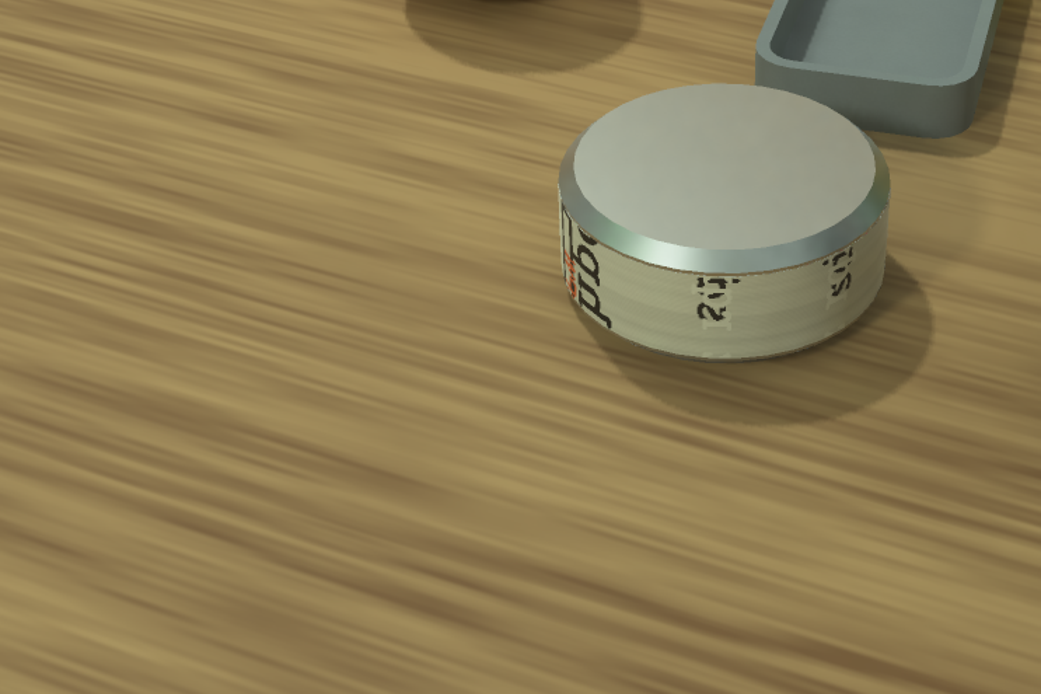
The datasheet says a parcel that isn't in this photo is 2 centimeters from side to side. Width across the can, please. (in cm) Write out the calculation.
Distance from the camera ≈ 51.6 cm
Edge pixels: (559, 223), (887, 223)
Size in pixels = 887 − 559 = 328 px
Focal length ≈ 2060 px
Real size = distance from the camera × size in pixels ÷ focal length = 51.6 × 328 ÷ 2060 = 8.2 cm
